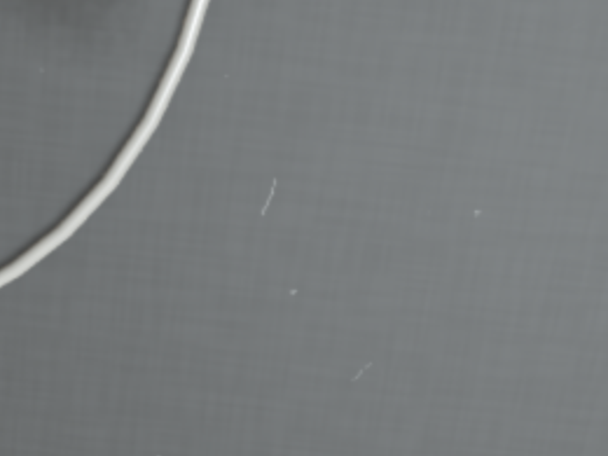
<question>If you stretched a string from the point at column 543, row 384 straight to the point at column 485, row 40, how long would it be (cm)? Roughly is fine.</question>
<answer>10 centimeters</answer>
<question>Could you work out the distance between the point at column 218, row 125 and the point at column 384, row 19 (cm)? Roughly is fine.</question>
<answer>5 centimeters</answer>
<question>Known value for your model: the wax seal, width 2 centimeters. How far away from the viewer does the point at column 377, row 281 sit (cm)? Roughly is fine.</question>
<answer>37 centimeters</answer>
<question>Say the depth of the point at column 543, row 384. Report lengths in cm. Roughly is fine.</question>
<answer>39 centimeters</answer>
